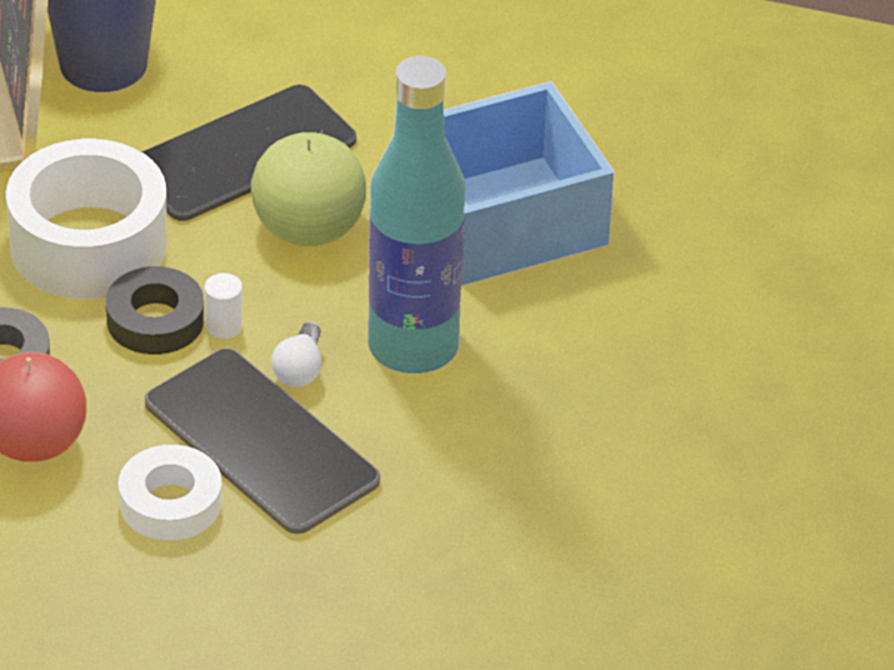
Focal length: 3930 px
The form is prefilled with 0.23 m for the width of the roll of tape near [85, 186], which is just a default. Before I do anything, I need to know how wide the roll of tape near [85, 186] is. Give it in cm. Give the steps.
Depth ≈ 259.5 cm
Endpoints: (9, 219), (165, 219)
Size in the image = 165 − 9 = 156 px
Actual size = depth × size in the image / focal length = 259.5 × 156 / 3930 = 10.3 cm
